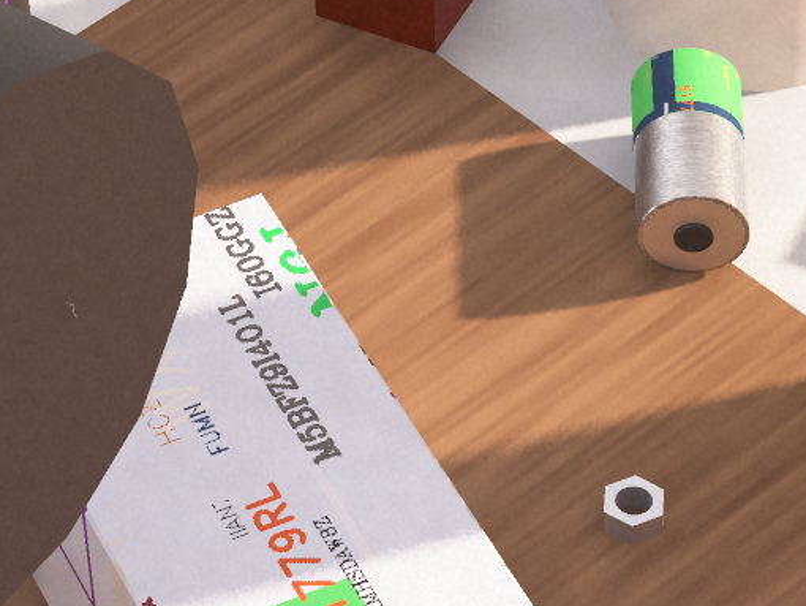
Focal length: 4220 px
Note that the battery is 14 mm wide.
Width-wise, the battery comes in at 14 mm.
